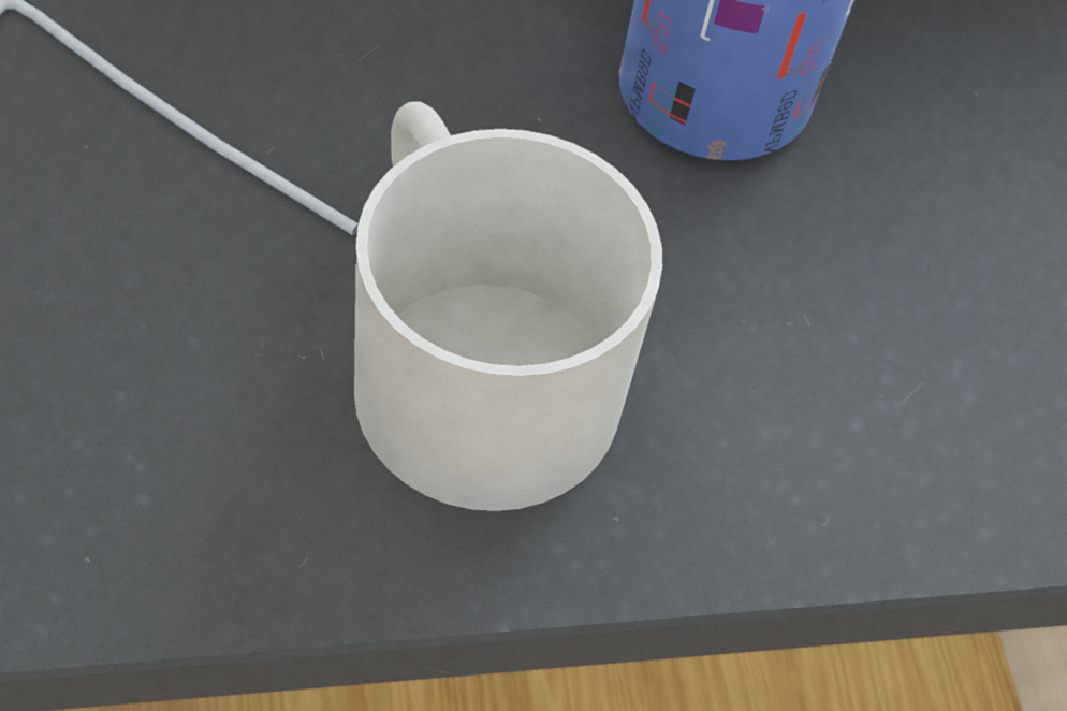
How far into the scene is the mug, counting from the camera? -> ~53.3 cm
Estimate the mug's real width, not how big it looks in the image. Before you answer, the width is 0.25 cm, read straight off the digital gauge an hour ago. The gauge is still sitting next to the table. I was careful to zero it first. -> I think there's been a mix-up: it looks like 8.2 cm, not 0.25 cm.
